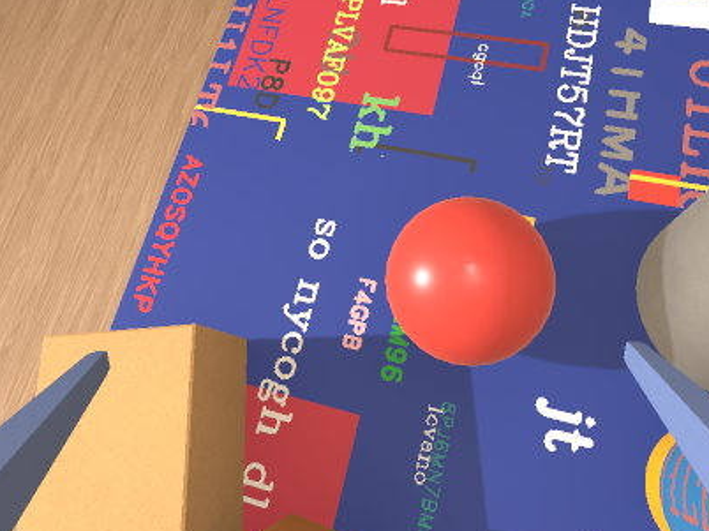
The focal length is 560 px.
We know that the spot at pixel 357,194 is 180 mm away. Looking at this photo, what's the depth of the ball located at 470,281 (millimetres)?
approximately 124 millimetres

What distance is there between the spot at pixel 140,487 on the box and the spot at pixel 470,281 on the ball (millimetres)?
approximately 87 millimetres

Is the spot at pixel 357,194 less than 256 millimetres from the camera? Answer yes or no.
yes

